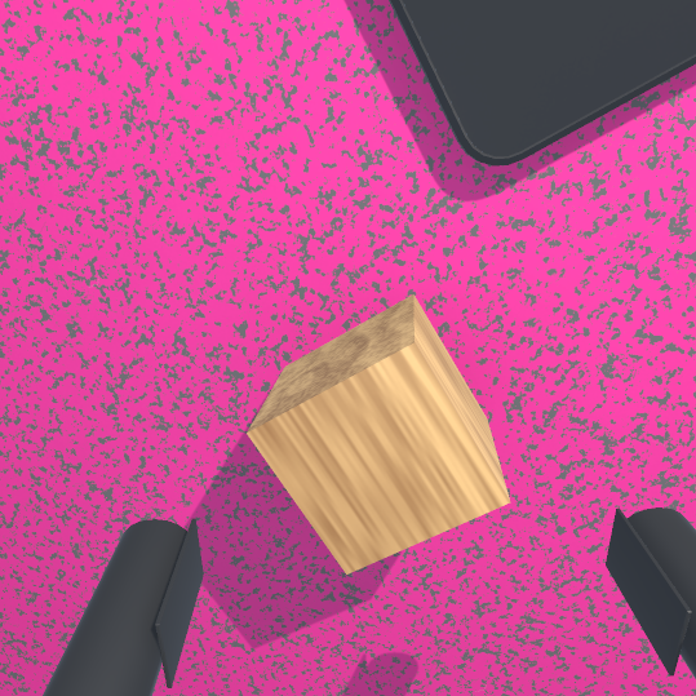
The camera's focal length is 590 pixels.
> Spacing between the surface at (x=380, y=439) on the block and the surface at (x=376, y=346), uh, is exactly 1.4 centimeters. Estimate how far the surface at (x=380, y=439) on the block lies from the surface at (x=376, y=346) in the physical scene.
I'll go with the given 1.4 centimeters.
